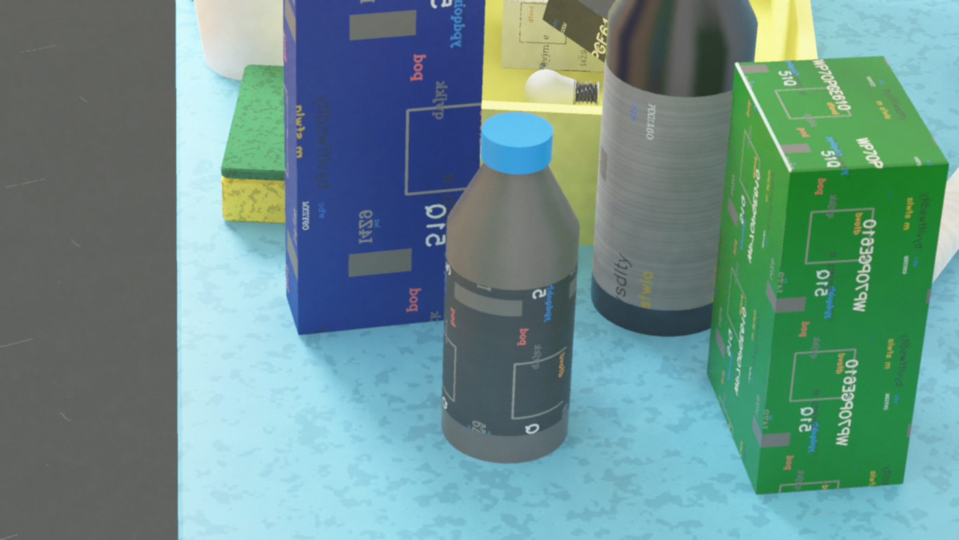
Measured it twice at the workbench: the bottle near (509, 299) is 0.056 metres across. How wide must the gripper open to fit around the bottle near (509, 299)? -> 0.056 metres.
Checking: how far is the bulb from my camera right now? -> 1.411 metres.
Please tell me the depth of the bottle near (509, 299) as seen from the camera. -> 1.113 metres.
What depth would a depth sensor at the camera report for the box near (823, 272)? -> 1.087 metres.
